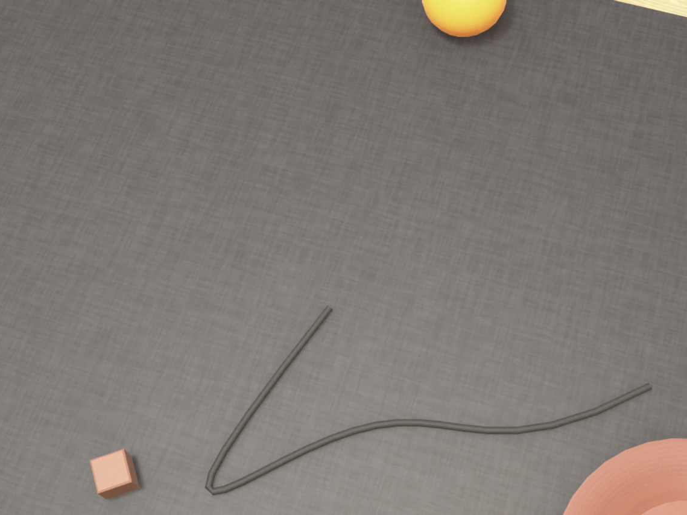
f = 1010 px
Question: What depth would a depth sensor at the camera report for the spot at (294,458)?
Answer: 812 millimetres.

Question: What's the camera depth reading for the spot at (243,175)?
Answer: 923 millimetres.

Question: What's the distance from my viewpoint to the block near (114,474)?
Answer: 790 millimetres.

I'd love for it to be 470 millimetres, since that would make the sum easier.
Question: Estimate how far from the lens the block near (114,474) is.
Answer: 790 millimetres.

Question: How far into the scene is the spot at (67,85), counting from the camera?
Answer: 971 millimetres.

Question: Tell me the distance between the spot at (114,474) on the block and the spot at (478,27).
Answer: 508 millimetres.

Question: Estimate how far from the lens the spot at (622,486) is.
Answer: 783 millimetres.

